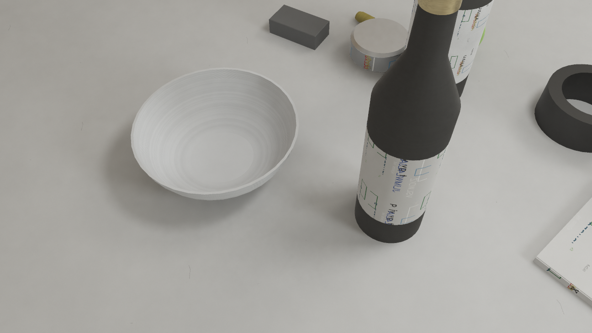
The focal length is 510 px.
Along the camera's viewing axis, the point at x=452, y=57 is 61.5 cm out.
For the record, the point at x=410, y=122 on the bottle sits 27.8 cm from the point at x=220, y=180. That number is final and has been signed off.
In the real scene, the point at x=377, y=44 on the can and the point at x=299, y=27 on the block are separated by 12.1 cm, point to point.
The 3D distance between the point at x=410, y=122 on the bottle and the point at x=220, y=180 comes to 27.8 cm.
